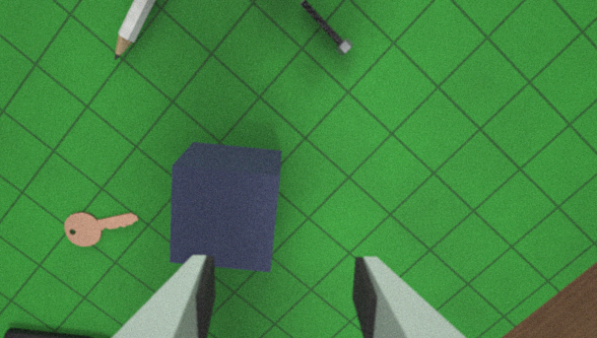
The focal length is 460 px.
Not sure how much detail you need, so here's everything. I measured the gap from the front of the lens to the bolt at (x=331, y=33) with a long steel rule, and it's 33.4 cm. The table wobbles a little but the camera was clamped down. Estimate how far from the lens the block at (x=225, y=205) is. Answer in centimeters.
About 30.1 cm.
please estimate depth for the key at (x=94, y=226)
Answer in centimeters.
About 37.3 cm.
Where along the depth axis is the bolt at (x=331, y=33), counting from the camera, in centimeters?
33.4 cm.
